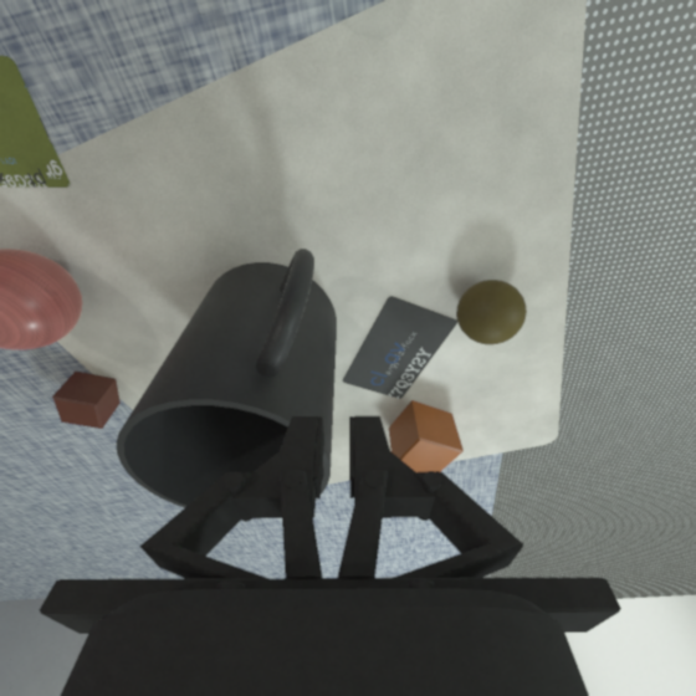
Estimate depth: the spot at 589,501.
About 2.26m
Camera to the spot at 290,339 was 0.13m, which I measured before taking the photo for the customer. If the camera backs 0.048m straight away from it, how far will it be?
0.178m
